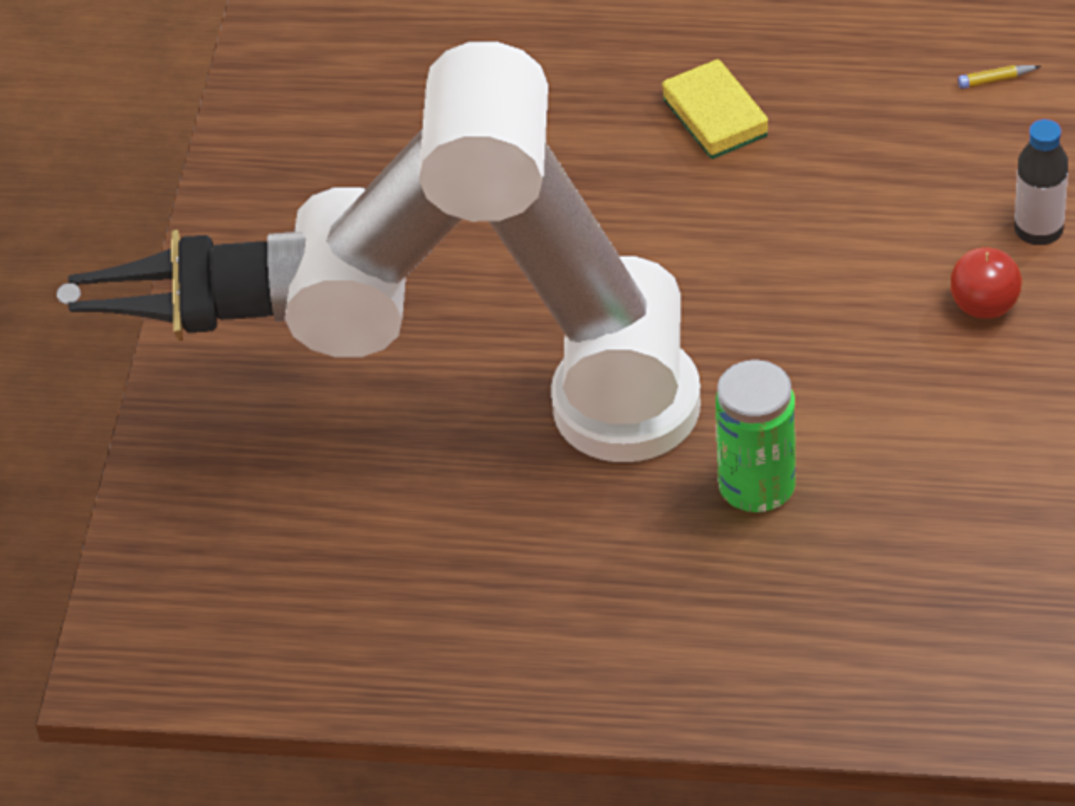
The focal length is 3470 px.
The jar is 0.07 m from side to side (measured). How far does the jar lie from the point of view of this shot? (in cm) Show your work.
True span = 7.0 cm (given)
Edge pixels: (718, 437), (793, 435)
Span in pixels = sqrt((793 - 718)^2 + (437 - 435)^2) = 75 px
Distance = focal length * true span / span in pixels = 3470 * 7.0 / 75 = 323.9 cm
